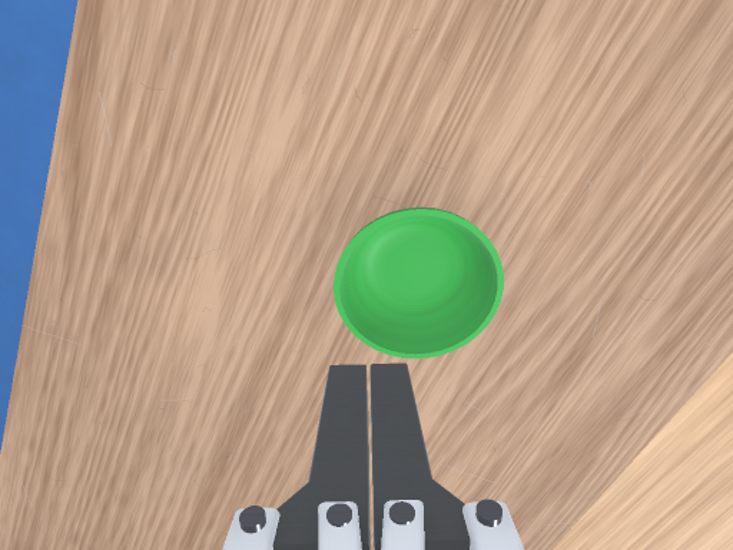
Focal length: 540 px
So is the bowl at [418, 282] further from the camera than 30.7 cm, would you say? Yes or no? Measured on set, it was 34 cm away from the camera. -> yes
